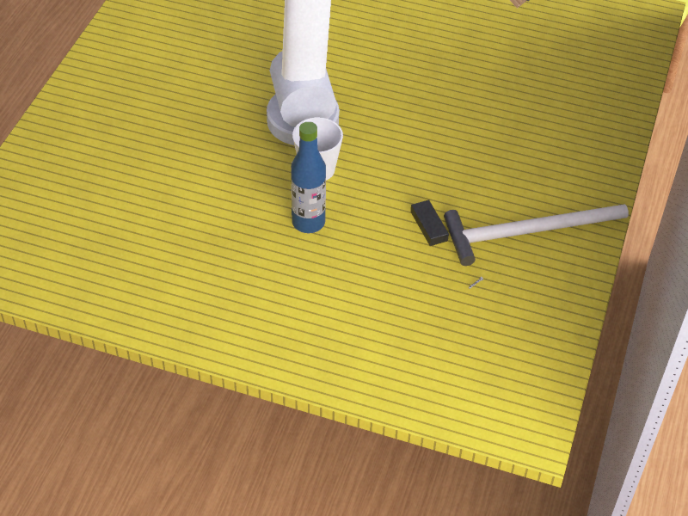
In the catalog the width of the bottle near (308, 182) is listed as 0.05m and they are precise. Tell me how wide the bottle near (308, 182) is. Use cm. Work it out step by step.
Physical size ≈ 5.0 cm (given)
There's nothing to calculate: the width is 5.0 cm.
